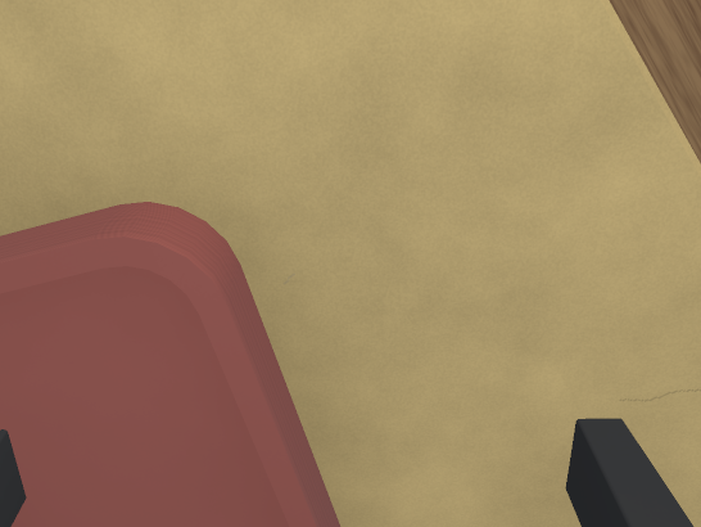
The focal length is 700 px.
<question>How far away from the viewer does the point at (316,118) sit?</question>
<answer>17.8cm</answer>
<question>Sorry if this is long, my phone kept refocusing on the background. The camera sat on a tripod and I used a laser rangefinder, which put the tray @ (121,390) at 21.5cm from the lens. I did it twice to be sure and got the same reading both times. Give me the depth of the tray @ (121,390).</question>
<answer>21.5cm</answer>
